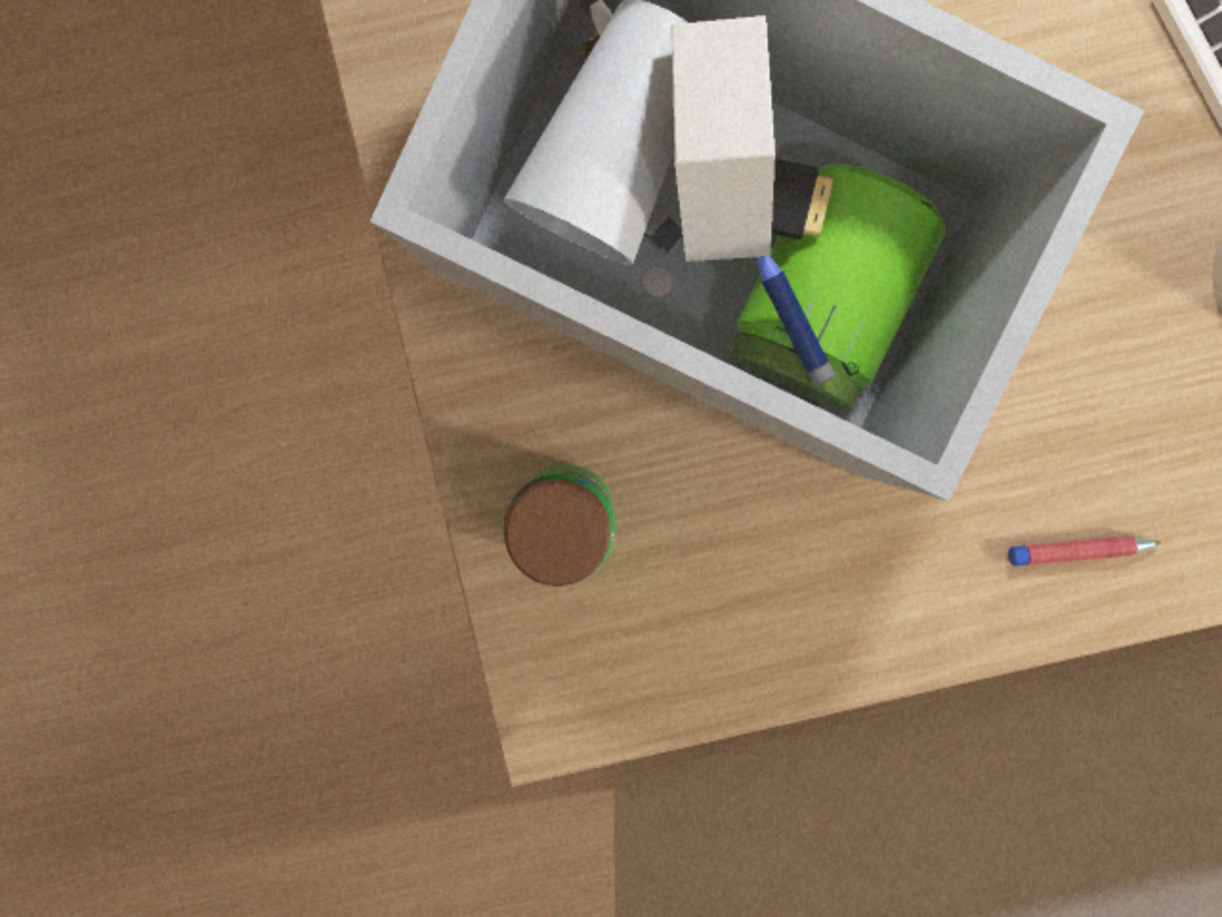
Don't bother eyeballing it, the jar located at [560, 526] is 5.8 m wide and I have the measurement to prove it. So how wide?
I think there's been a mix-up: it looks like 5.8 centimeters, not 5.8 m.
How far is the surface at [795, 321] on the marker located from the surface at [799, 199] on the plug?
6.9 centimeters
